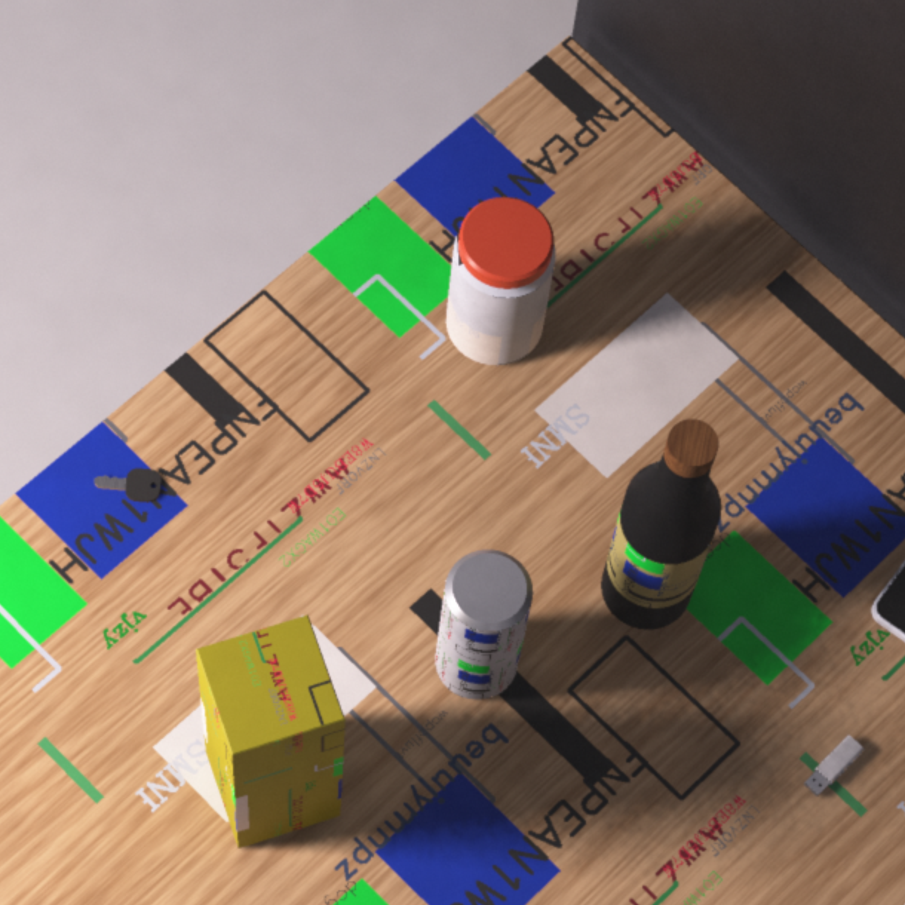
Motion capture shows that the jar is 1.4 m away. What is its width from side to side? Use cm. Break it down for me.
Distance = 140.0 cm (given)
Edges: (451, 274), (550, 288)
Size in the image = √((550 - 451)² + (288 - 274)²) = 100 px
Focal length ≈ 2780 px
True size = distance × size in the image / focal length = 140.0 × 100 / 2780 = 5.0 cm
